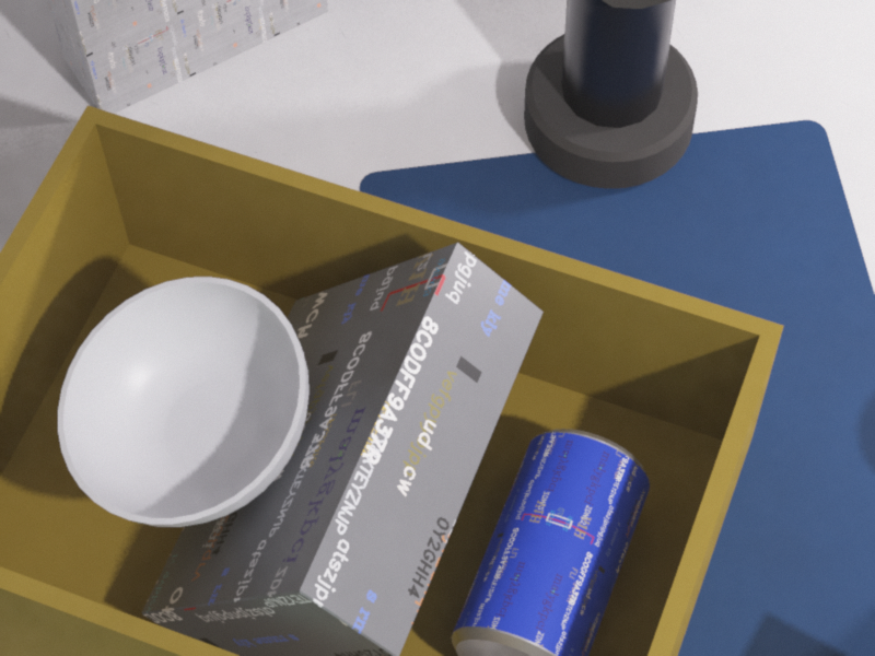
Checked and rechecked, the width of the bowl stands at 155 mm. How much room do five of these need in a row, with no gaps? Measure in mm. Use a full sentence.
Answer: That comes to 775 mm.
